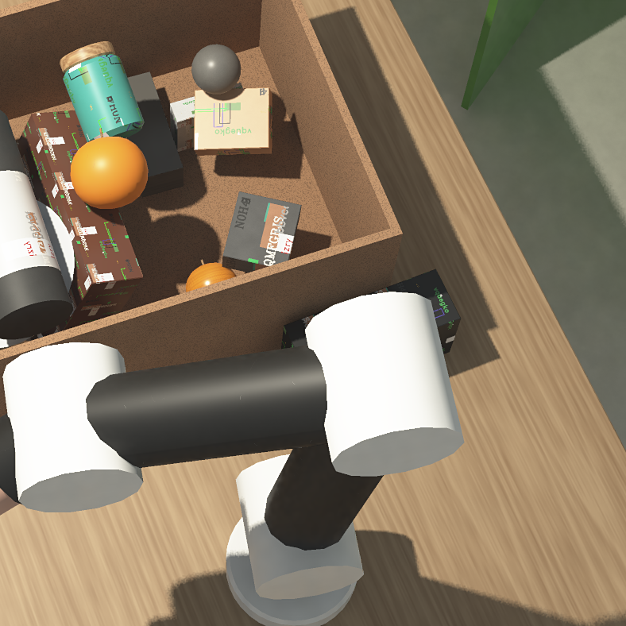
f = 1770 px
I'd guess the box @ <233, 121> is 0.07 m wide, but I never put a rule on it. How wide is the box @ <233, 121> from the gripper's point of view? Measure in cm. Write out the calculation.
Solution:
Depth ≈ 204.3 cm
Edges: (195, 122), (271, 120)
Span in pixels = sqrt((271 - 195)^2 + (122 - 120)^2) = 76 px
Actual span = depth * span in pixels / focal length = 204.3 * 76 / 1770 = 8.8 cm
